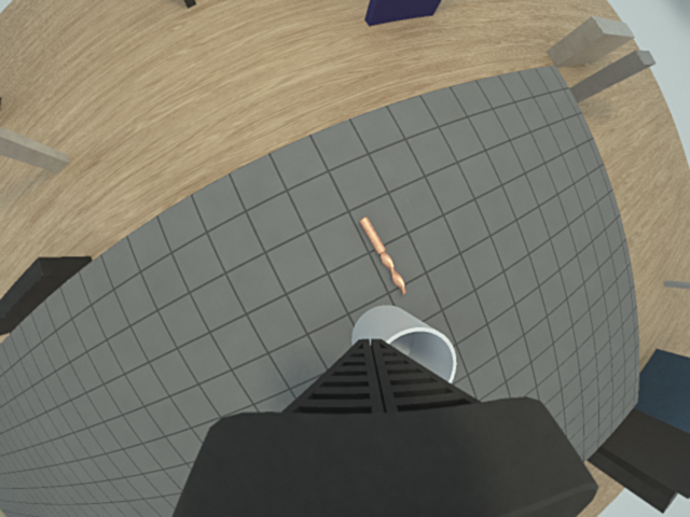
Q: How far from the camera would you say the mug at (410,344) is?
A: ~32 centimeters
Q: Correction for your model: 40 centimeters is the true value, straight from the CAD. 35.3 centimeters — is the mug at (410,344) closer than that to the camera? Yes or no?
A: no
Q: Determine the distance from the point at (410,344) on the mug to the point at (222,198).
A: ~33 centimeters
